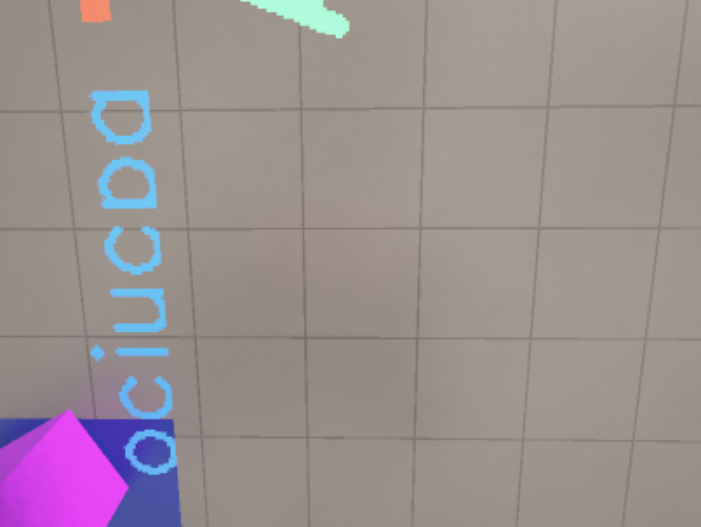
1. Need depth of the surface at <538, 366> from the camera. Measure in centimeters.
12
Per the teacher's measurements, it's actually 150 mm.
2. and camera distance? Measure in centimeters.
15
